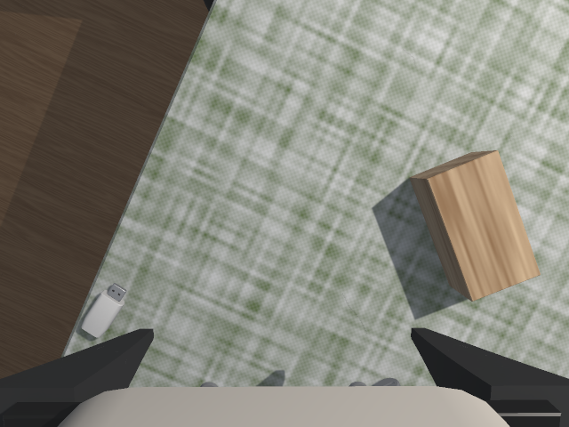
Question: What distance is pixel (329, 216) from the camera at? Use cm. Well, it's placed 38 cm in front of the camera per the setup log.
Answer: 38 cm

